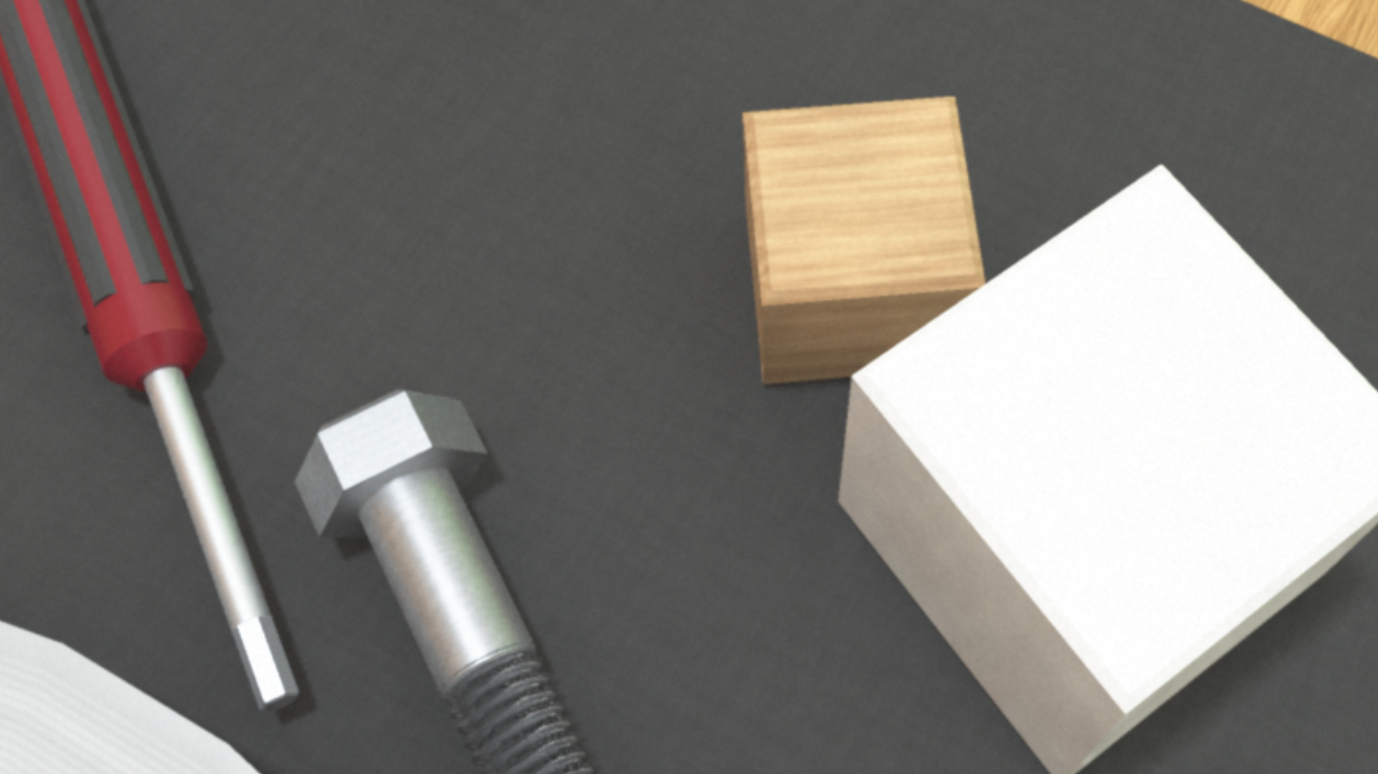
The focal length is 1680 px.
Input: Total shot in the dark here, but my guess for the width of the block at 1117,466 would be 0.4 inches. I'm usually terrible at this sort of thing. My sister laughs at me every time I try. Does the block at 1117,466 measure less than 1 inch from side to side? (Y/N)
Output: N
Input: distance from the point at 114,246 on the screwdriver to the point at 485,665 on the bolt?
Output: That's roughly 2.9 inches.
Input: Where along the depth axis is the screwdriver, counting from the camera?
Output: It's about 8.3 inches away.
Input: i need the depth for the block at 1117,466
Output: Looks like 6.6 inches.
